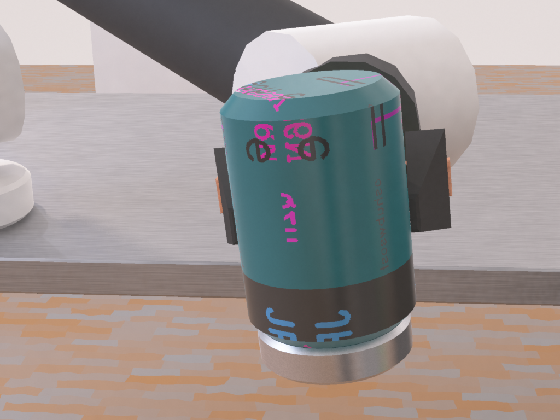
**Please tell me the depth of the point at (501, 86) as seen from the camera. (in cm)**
approx. 480.7cm

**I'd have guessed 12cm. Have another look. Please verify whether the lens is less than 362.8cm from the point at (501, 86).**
nope

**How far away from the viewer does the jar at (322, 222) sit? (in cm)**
approx. 30.3cm

